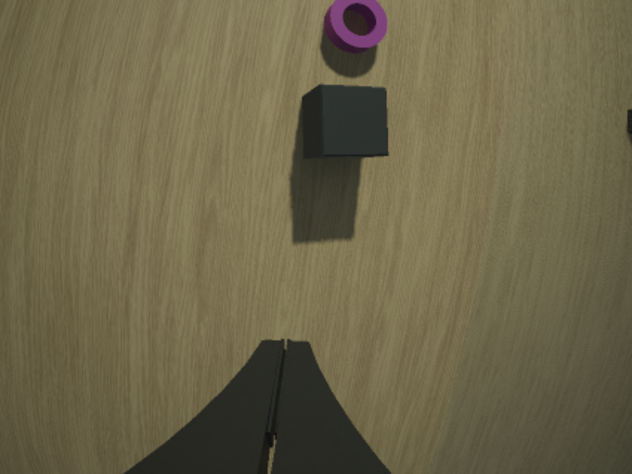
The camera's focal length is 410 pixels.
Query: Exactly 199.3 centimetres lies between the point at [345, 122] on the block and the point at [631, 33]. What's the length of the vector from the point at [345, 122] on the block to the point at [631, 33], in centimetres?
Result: 199.3
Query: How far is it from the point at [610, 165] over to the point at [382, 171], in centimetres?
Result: 155.4
